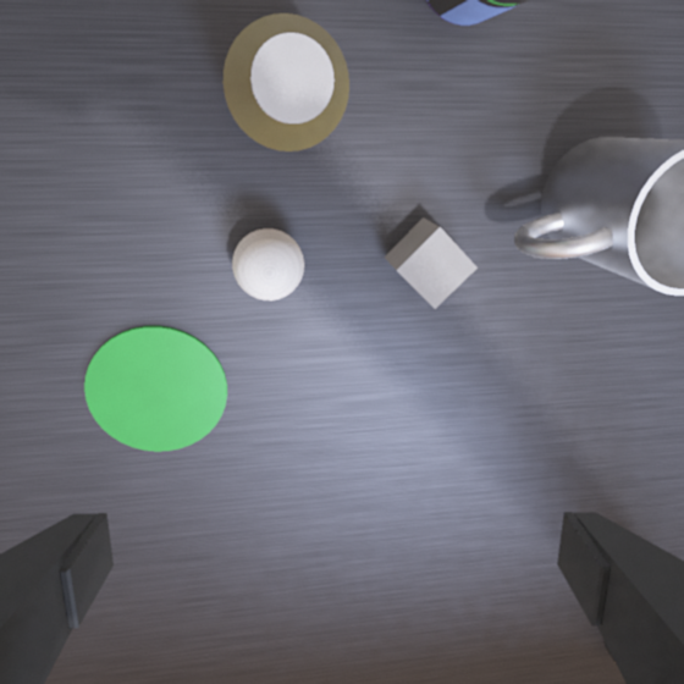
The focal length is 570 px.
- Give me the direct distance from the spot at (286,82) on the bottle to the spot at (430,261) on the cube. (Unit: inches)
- 5.7in
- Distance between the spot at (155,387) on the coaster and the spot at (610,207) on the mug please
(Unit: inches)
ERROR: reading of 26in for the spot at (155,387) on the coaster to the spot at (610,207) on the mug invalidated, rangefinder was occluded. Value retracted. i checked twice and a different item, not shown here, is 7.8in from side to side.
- 11in
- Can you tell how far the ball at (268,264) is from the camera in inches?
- 12.1in
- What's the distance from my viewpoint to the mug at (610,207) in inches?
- 11.4in
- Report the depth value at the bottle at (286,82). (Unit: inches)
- 8.2in
